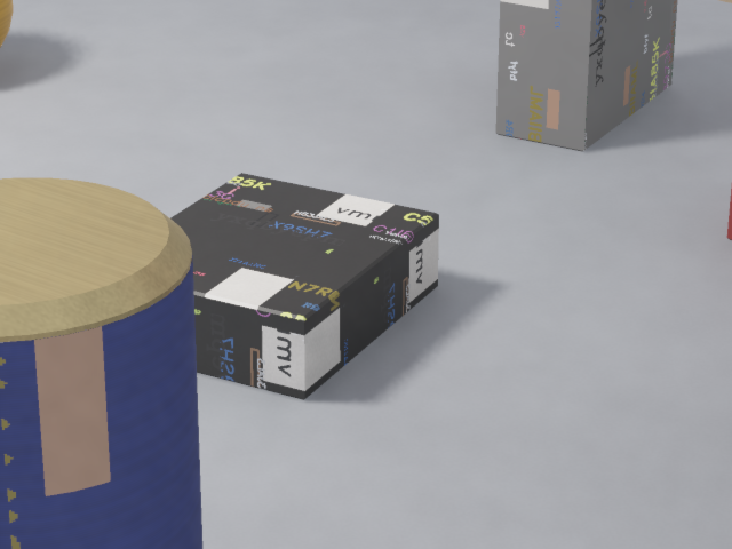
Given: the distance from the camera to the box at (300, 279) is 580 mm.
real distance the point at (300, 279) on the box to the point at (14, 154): 201 mm
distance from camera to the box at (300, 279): 580 mm
